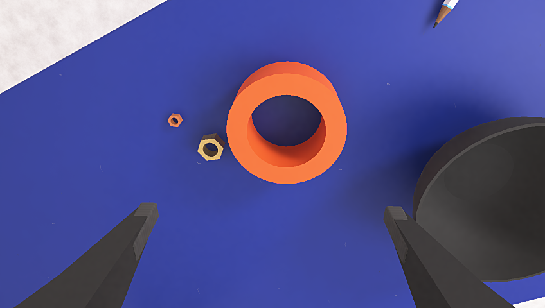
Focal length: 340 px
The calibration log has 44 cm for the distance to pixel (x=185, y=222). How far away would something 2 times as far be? 88 cm.
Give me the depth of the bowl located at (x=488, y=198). 39.8 cm.
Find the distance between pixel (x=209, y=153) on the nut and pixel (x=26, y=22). 111.7 cm.
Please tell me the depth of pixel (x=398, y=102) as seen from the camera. 35.4 cm.
